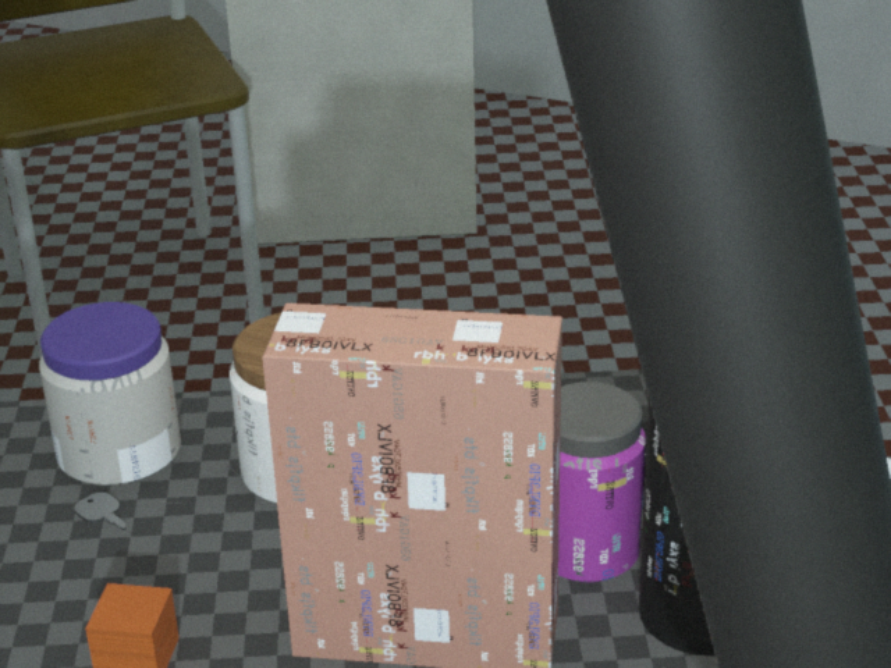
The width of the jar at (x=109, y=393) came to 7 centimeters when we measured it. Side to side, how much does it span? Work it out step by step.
True span ≈ 7.0 cm (your figure)
So the width is 7.0 cm.
